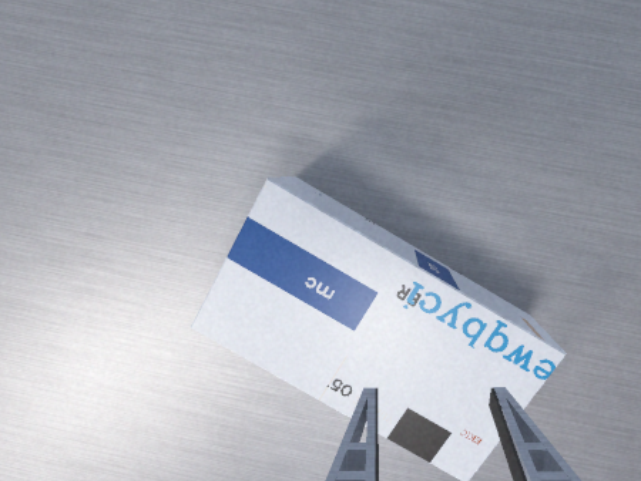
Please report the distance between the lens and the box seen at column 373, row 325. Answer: around 19.4 centimetres
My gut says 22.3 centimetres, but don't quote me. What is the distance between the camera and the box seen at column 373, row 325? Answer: around 19.4 centimetres
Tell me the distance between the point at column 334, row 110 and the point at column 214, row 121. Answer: around 6.8 centimetres
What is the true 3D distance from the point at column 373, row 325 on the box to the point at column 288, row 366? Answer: around 4.7 centimetres
